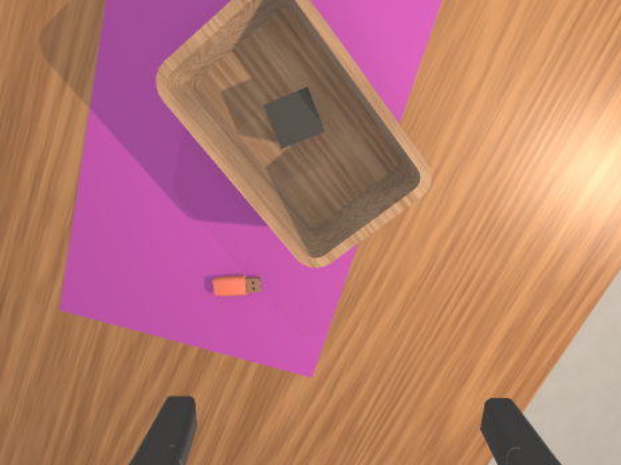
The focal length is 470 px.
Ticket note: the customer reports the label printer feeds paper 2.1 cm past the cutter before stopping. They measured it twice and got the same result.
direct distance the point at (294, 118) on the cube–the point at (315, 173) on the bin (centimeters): 5.5
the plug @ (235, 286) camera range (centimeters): 38.5
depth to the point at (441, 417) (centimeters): 43
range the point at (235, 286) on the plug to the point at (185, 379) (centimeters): 10.9
